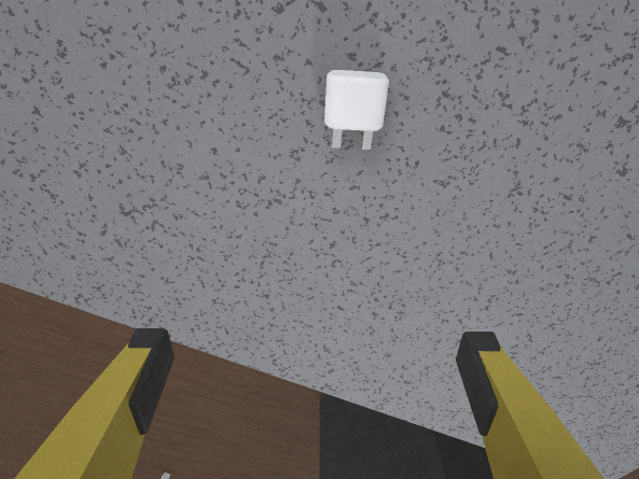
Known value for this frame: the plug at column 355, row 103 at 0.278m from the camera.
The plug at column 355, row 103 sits 0.278m from the camera.
